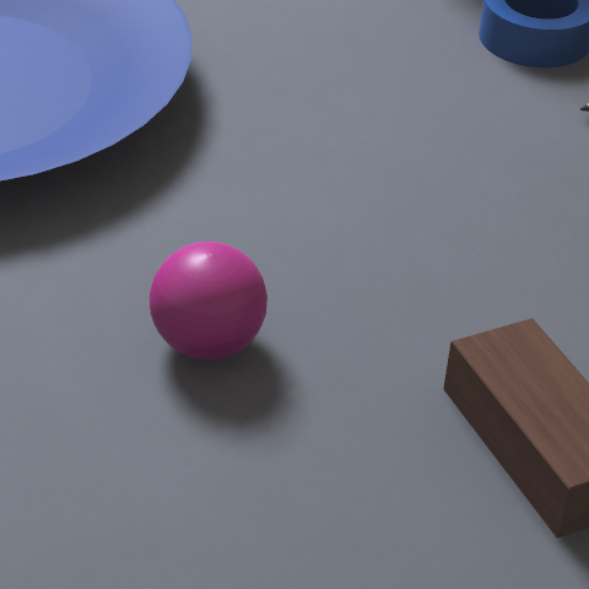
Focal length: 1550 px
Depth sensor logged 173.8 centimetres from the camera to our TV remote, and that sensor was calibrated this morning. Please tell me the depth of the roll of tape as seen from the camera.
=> ~65.9 centimetres
